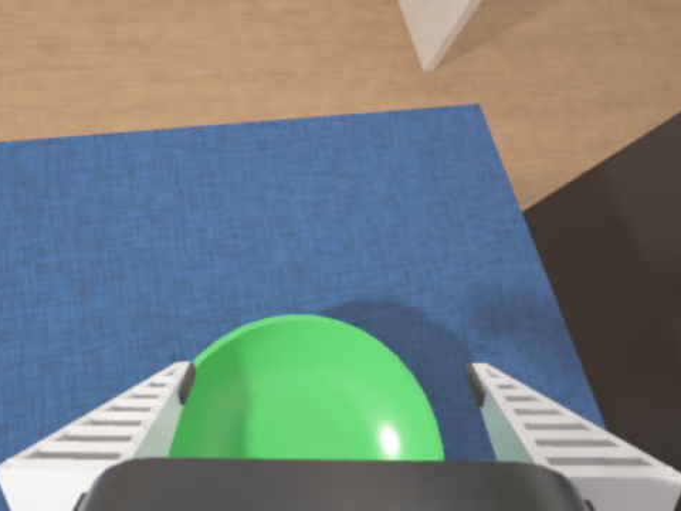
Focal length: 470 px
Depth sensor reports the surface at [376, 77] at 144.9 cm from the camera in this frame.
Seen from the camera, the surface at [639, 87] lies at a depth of 177.2 cm.
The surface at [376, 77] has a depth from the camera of 144.9 cm.
